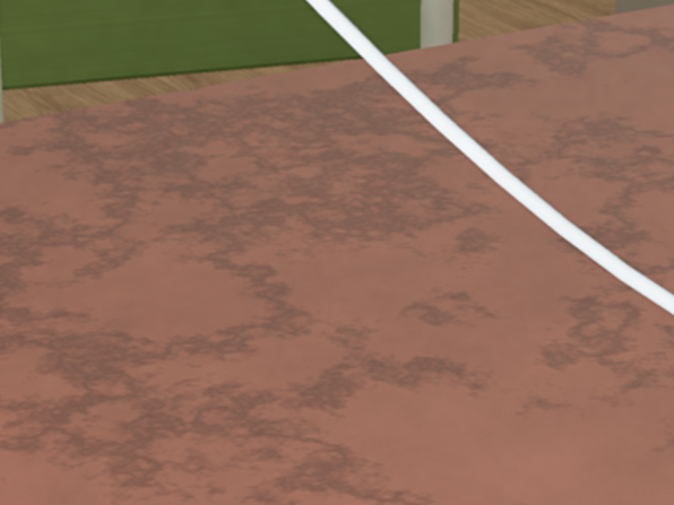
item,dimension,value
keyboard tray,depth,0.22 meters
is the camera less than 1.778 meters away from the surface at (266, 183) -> Yes.
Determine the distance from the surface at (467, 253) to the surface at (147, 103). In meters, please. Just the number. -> 0.261
